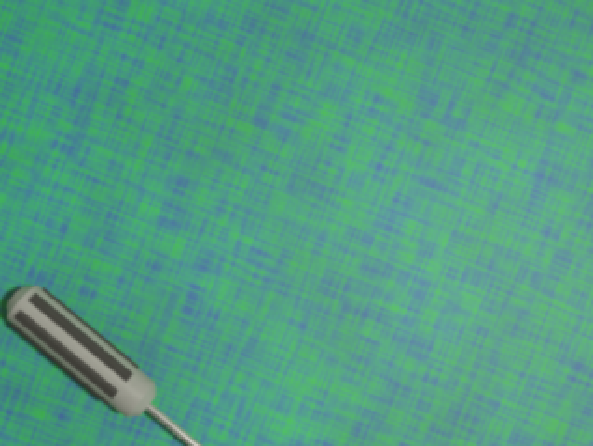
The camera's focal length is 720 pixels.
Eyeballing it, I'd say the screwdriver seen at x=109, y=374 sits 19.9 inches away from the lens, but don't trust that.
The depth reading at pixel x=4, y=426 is 8.9 inches.
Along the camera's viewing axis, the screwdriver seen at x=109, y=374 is 8.5 inches out.
